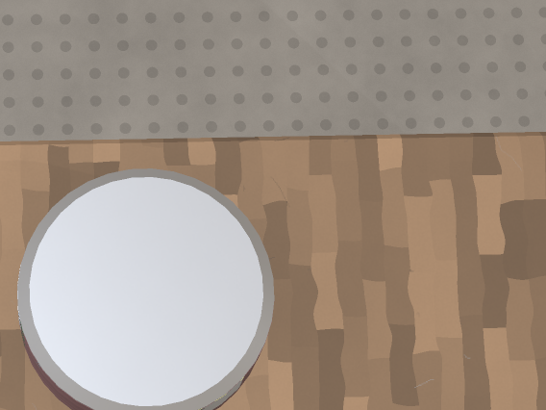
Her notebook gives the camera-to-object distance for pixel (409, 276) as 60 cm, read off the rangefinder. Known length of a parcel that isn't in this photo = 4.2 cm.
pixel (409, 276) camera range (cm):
60
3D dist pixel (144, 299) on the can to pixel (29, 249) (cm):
3.1
